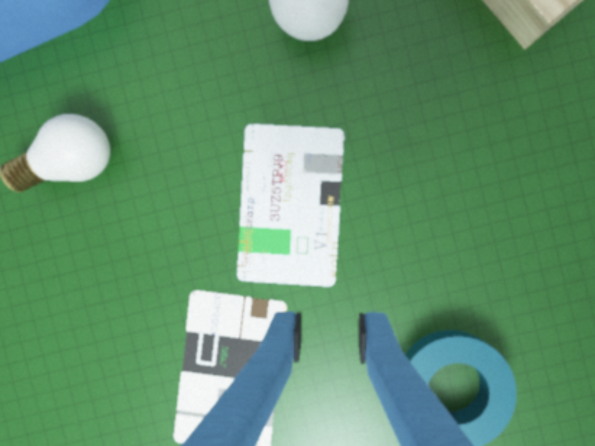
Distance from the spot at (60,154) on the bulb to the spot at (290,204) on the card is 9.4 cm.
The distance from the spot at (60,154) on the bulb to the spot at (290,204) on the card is 9.4 cm.
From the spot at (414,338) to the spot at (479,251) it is 4.8 cm.
